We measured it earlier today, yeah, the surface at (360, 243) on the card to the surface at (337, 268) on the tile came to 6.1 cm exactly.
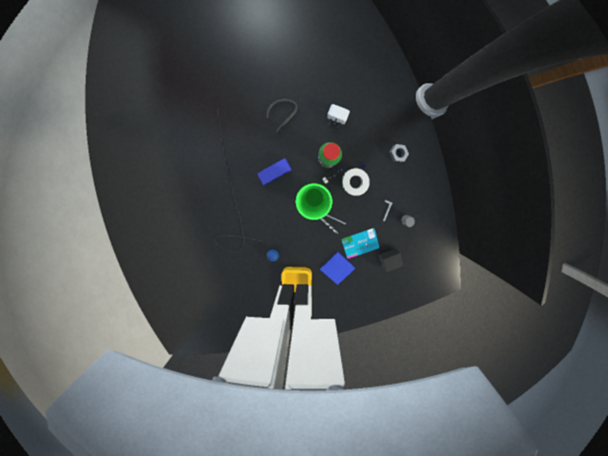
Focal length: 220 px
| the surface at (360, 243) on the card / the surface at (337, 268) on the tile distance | 6.1 cm |
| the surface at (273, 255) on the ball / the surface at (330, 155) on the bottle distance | 19.7 cm |
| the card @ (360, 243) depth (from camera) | 38.8 cm |
